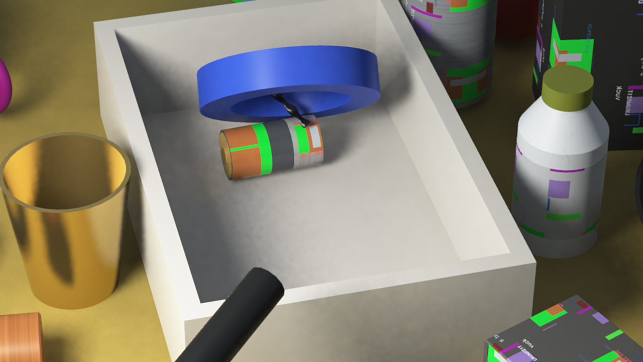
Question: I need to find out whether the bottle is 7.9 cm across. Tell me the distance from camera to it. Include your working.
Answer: True size ≈ 5.4 cm
Edges: (515, 157), (604, 166)
Size in the image = √((604 - 515)² + (166 - 157)²) = 89 px
Focal length ≈ 2010 px
Depth = focal length · true size / size in the image = 2010 · 5.4 / 89 = 122.0 cm
